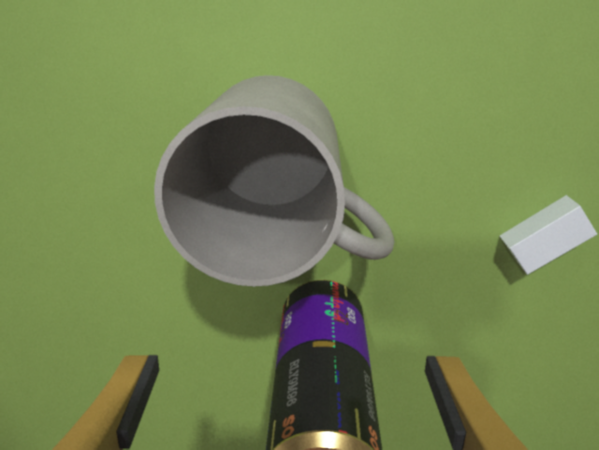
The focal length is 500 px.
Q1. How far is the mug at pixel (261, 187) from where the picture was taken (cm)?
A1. 29.9cm

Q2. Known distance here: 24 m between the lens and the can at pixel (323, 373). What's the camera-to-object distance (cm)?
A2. It looks closer to 23.9cm, so I'd double-check that 24 m.

